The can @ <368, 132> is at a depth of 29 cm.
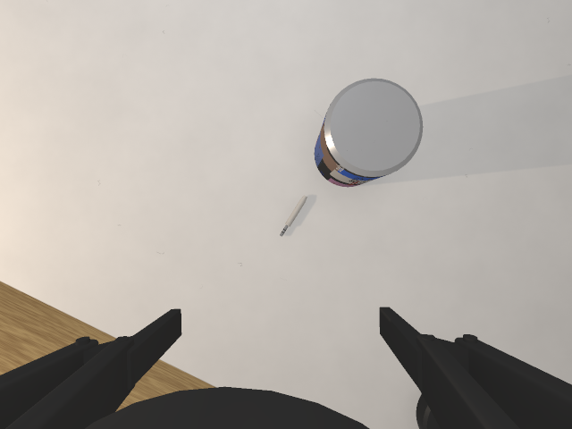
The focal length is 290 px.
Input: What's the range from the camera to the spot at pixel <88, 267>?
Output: About 45 cm
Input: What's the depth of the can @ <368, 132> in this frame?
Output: 29 cm
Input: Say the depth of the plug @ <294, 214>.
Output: About 43 cm
